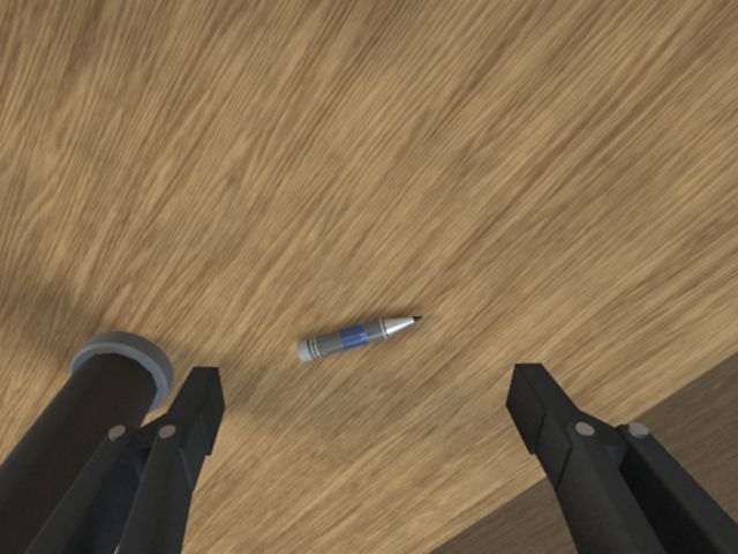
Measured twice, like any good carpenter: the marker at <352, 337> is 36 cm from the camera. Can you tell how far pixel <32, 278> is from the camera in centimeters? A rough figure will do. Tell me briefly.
The range from the camera to pixel <32, 278> is 33 cm.
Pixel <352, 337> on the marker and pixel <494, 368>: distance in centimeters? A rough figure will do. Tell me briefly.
Pixel <352, 337> on the marker and pixel <494, 368> are 14 cm apart.
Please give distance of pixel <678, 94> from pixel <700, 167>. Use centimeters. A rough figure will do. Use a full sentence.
Measured point to point, pixel <678, 94> and pixel <700, 167> are 6 cm apart.
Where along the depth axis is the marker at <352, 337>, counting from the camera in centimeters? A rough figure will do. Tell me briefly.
The scene depth at the marker at <352, 337> is 36 cm.
